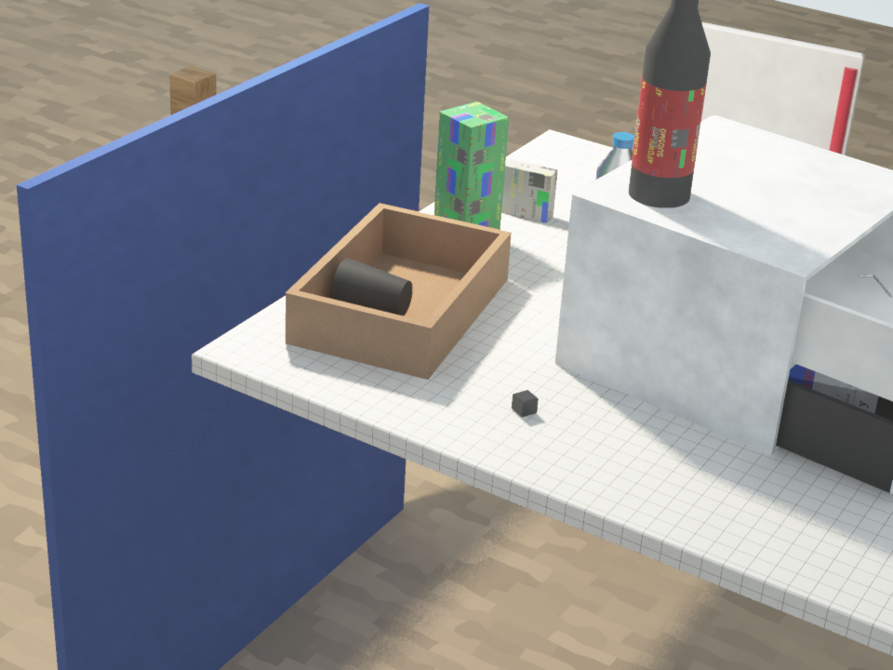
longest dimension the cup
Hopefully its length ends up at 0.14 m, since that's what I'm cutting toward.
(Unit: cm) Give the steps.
Distance ~ 213.5 cm
Edges: (334, 277), (411, 296)
Span in pixels = sqrt((411 - 334)**2 + (296 - 277)**2) = 79 px
Focal length ~ 1620 px
Physical span = distance * span in pixels / focal length = 213.5 * 79 / 1620 = 10.4 cm
